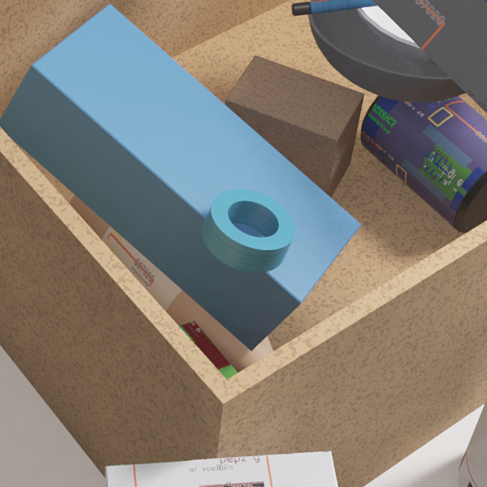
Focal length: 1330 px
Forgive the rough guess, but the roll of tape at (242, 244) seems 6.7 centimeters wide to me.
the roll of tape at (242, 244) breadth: 5.1 centimeters.
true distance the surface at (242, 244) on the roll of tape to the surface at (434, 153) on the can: 24.5 centimeters.
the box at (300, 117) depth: 95.3 centimeters.
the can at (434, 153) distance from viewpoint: 95.4 centimeters.
